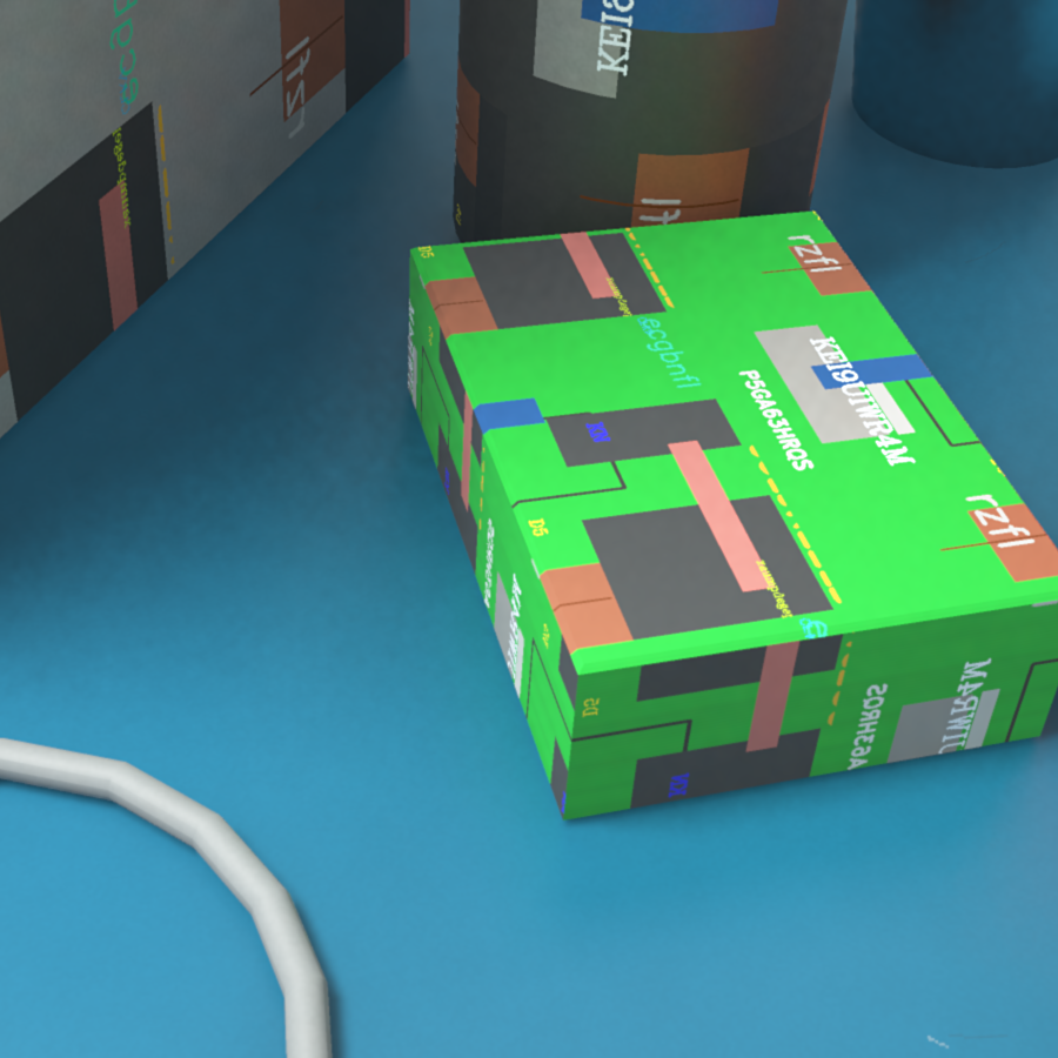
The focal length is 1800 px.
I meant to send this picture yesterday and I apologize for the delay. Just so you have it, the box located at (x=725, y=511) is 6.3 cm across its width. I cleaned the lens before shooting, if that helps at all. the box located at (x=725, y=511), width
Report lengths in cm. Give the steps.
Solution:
Actual span ≈ 6.3 cm (from the question)
There's nothing to calculate: the width is 6.3 cm.
